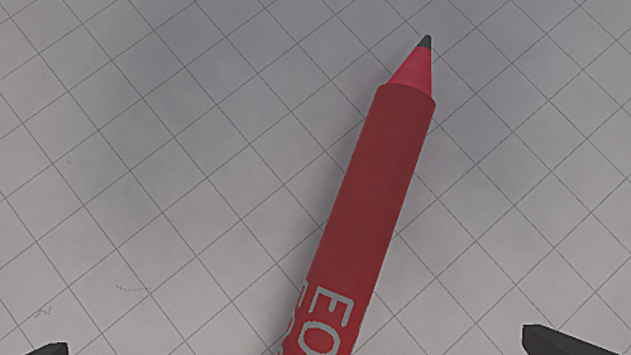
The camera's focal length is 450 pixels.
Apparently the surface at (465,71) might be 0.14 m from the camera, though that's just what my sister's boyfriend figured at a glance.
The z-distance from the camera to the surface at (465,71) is 0.15 m.
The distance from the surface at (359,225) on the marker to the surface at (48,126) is 0.1 m.
